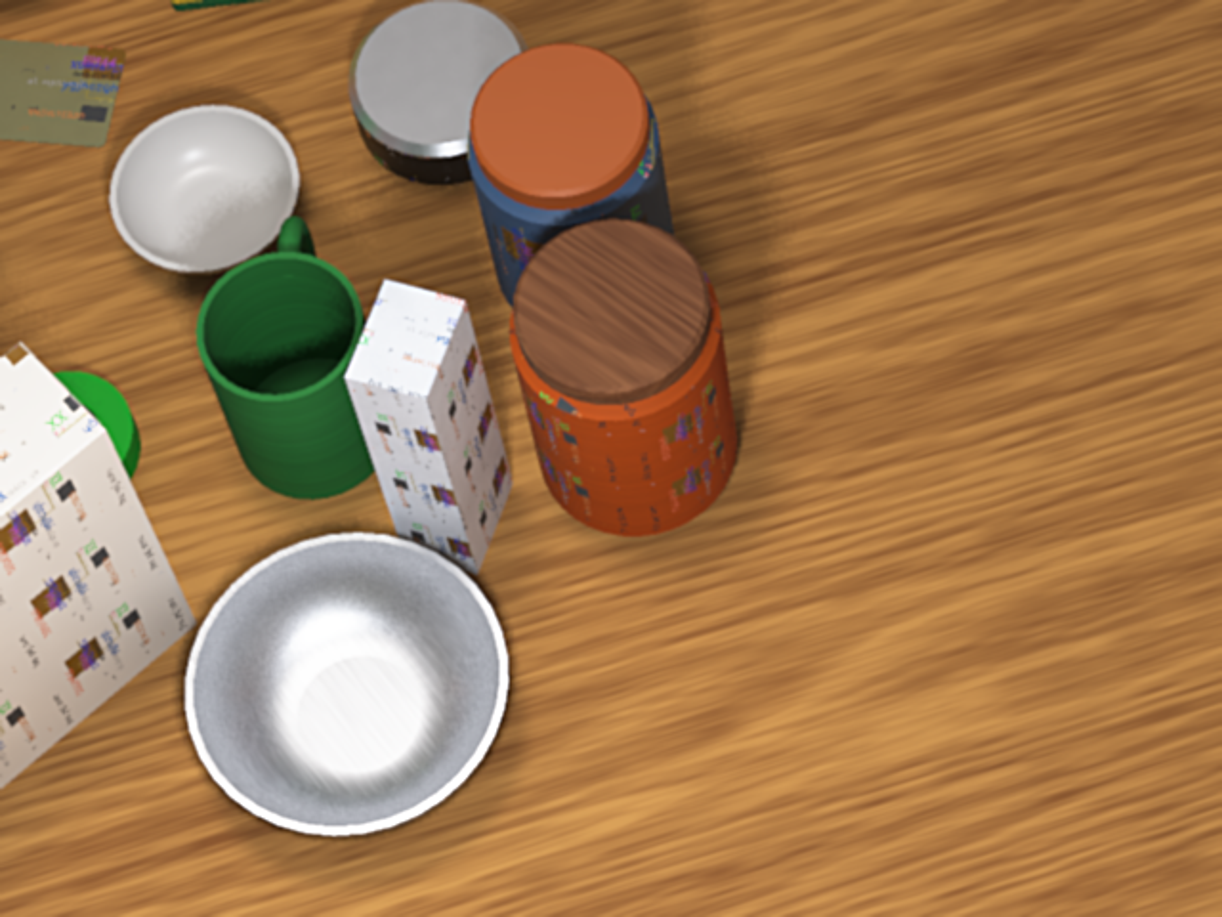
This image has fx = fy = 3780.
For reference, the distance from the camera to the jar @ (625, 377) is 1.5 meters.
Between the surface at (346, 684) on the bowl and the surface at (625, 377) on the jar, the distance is 0.2 meters.
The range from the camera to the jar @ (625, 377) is 1.5 meters.
